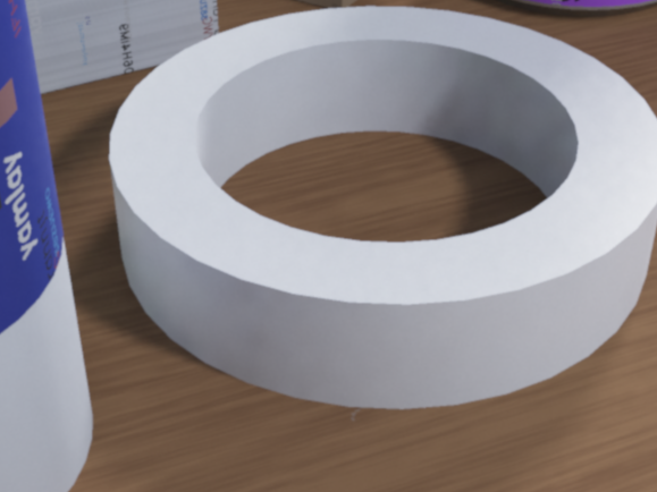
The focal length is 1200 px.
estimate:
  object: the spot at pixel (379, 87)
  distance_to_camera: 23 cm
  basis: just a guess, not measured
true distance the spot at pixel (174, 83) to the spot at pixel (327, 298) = 8 cm
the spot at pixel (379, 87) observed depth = 28 cm
